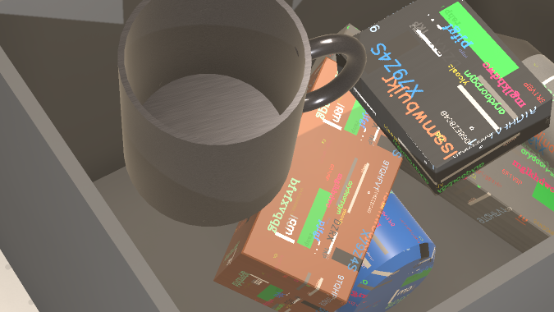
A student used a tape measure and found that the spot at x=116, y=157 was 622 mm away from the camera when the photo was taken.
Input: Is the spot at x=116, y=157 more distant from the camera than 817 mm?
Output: no
